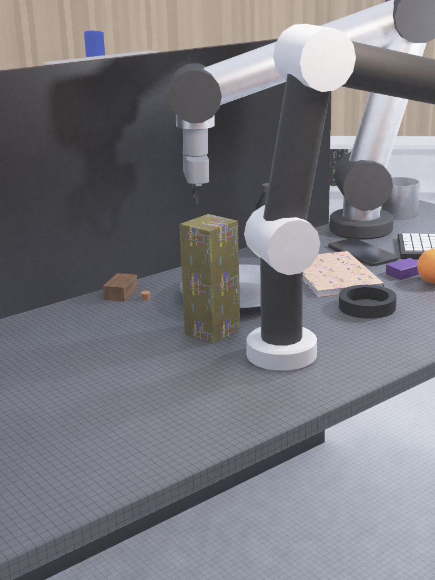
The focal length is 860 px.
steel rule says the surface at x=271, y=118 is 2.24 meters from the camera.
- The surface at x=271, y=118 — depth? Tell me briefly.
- Depth: 2.24 meters.
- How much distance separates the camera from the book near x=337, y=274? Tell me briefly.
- 1.67 meters from the camera.
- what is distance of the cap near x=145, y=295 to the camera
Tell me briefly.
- Depth: 1.61 meters.
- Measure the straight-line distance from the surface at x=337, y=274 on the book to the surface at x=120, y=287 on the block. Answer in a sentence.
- I get 0.42 meters.
